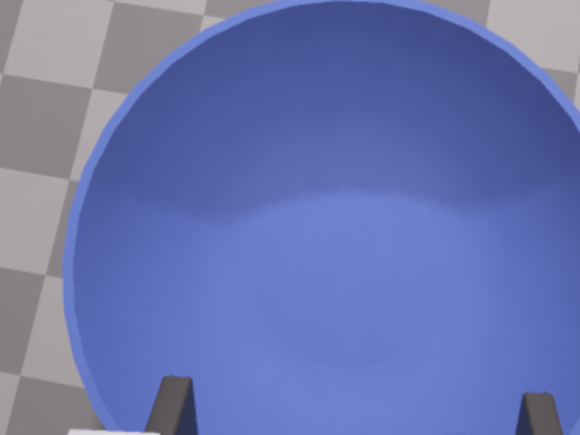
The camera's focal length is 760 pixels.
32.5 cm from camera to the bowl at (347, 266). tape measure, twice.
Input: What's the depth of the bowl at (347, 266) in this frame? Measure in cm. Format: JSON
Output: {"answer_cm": 32.5}
